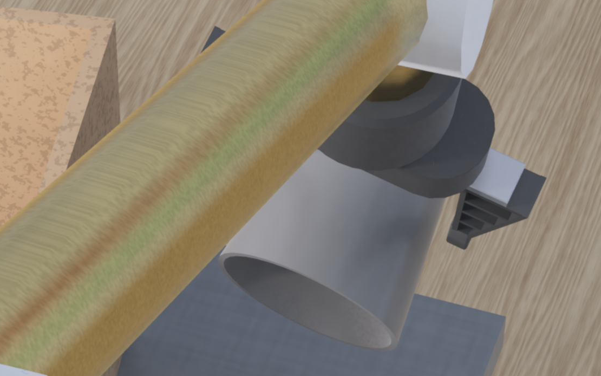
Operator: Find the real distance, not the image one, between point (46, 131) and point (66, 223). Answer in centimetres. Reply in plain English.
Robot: The direct distance between point (46, 131) and point (66, 223) works out to 60.6cm.
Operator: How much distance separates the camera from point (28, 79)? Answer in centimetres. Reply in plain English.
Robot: The range from the camera to point (28, 79) is 122cm.
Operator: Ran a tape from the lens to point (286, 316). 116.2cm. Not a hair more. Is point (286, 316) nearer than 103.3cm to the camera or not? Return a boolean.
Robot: false
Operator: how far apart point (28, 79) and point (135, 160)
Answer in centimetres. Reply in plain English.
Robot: The direct distance between point (28, 79) and point (135, 160) works out to 55.2cm.
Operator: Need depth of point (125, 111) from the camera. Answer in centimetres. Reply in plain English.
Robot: Point (125, 111) sits 280.4cm from the camera.
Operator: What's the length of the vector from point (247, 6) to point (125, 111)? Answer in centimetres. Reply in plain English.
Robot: A straight line from point (247, 6) to point (125, 111) would be 23.6cm long.
